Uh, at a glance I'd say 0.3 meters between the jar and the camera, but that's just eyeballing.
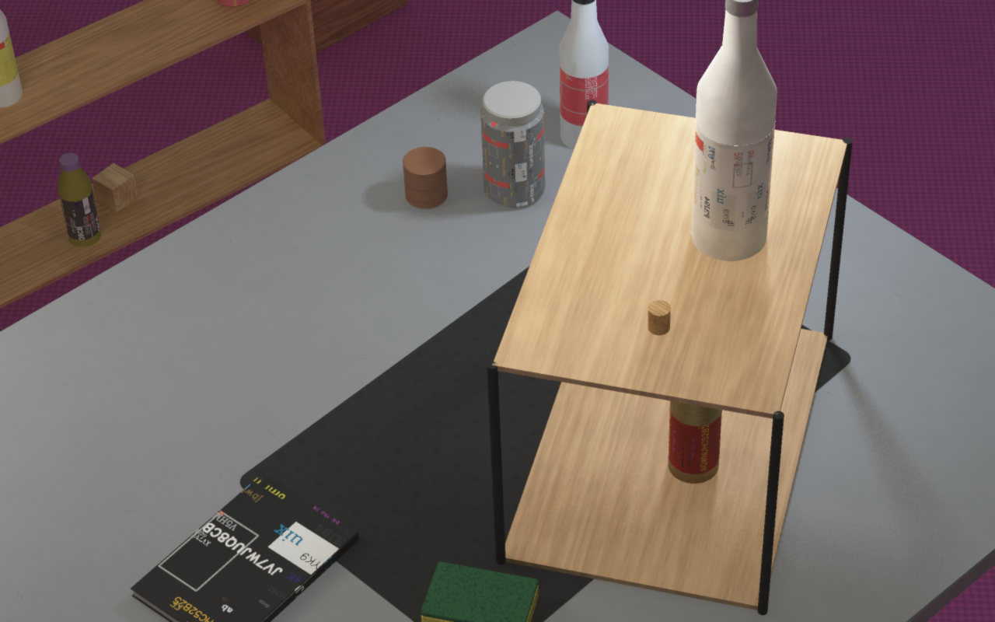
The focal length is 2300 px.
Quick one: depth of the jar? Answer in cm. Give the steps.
Real size ≈ 7.3 cm
Edge pixels: (482, 144), (543, 143)
Size in the image = √((543 − 482)² + (144 − 143)²) = 61 px
Distance from the camera = focal length × real size / size in the image = 2300 × 7.3 / 61 = 275.2 cm
